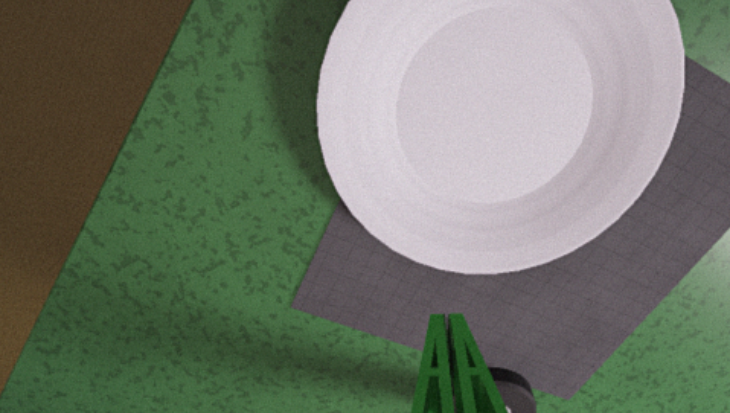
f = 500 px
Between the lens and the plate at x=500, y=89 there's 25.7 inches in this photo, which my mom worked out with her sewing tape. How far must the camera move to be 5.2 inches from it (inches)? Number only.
20.5

